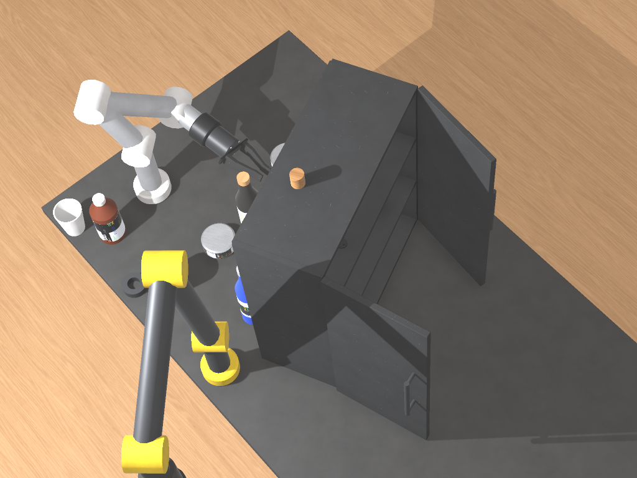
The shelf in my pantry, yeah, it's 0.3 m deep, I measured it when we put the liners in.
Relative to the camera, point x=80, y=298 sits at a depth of 3.99 m.
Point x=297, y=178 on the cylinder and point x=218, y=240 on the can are 0.62 m apart.
